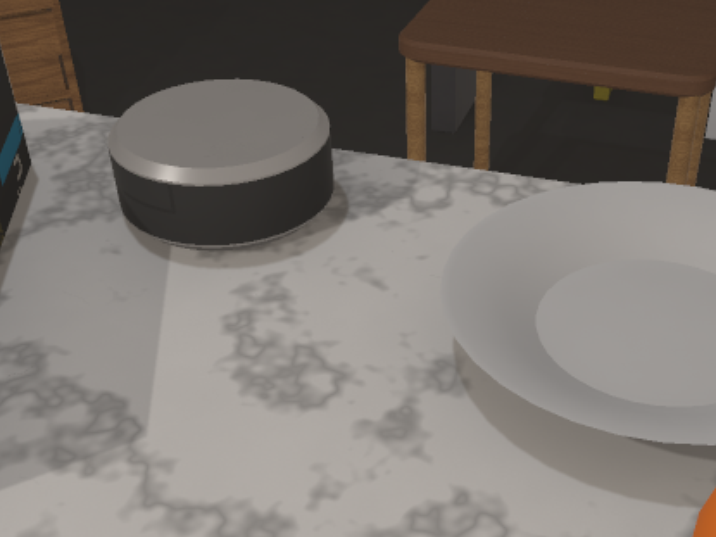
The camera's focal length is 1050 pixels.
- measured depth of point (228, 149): 15.7 inches.
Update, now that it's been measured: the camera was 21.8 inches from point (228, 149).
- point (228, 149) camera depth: 21.8 inches.
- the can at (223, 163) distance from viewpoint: 21.3 inches.
